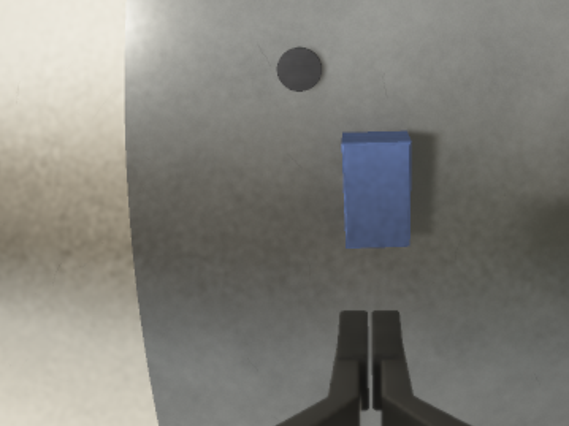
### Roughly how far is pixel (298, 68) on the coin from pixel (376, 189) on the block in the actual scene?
2.3 inches

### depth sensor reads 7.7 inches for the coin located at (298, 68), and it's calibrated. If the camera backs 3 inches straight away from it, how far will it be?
10.7 inches

